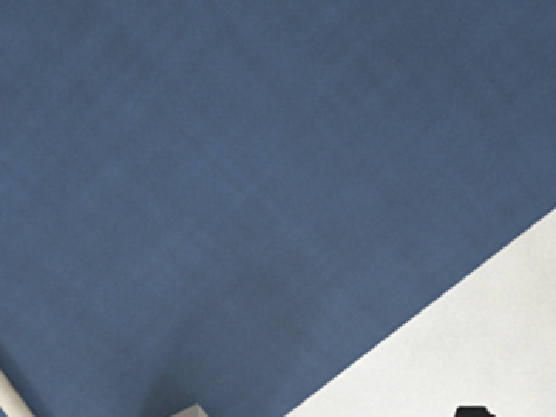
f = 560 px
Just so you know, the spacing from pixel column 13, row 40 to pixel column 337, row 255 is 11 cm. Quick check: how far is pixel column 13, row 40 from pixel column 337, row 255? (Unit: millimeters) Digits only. 110
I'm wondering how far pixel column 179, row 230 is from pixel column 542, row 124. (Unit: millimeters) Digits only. 108
